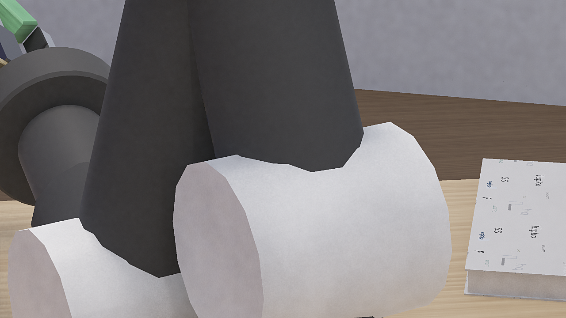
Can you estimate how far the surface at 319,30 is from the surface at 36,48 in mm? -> around 346 millimeters
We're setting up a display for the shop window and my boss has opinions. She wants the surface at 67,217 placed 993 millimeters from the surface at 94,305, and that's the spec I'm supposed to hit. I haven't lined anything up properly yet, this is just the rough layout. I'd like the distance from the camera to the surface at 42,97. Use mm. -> around 957 millimeters
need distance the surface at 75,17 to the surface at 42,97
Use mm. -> around 2424 millimeters
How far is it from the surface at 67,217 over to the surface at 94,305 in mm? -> around 75 millimeters
